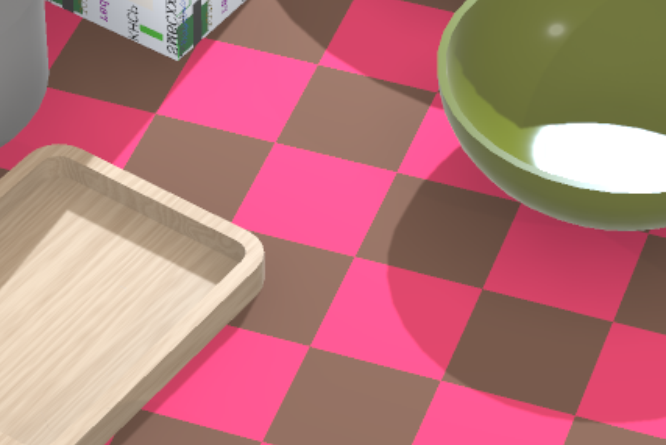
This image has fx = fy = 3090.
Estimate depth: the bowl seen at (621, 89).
108.8 cm
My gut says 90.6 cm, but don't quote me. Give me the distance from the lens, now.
108.8 cm
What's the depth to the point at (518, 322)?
101 cm
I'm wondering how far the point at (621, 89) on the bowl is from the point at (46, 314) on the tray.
22.5 cm
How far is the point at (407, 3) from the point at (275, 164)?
10 cm
